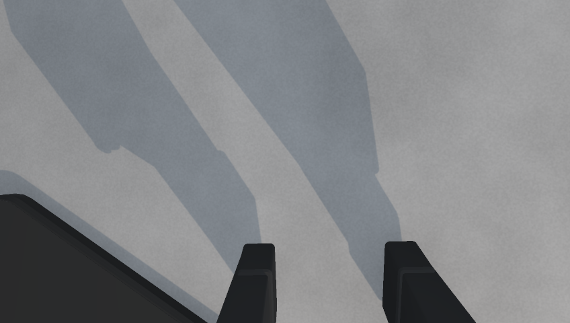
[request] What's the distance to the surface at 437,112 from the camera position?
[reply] ~12.3 centimetres
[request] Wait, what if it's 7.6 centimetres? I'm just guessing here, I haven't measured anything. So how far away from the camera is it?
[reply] ~12.3 centimetres
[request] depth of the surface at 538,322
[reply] ~11.9 centimetres
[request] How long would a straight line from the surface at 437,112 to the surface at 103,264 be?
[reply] ~12 centimetres
